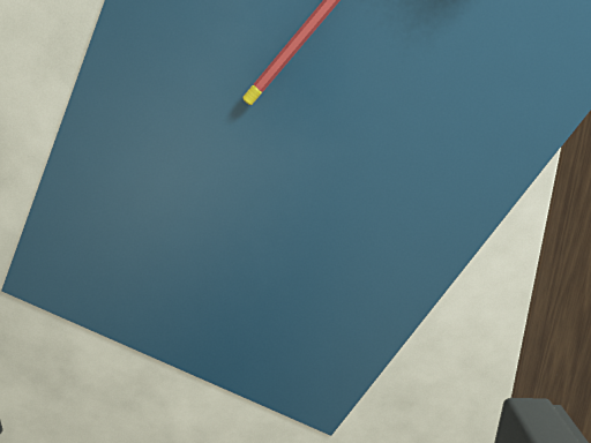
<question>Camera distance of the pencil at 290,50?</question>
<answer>Roughly 27.5 centimeters.</answer>
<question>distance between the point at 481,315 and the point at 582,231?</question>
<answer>Roughly 60.3 centimeters.</answer>
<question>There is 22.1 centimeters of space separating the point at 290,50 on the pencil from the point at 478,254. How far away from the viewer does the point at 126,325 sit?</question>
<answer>Roughly 39.4 centimeters.</answer>
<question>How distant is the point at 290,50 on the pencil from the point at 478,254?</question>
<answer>22.1 centimeters.</answer>
